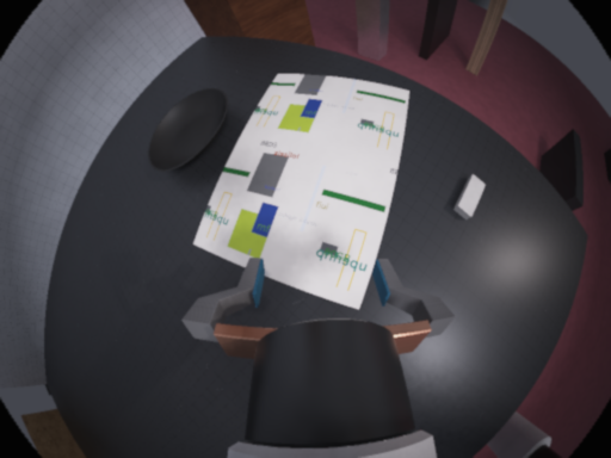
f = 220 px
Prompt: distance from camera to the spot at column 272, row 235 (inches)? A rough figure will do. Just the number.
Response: 9

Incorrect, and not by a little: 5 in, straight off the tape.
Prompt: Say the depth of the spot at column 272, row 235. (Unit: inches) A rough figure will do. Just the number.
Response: 5

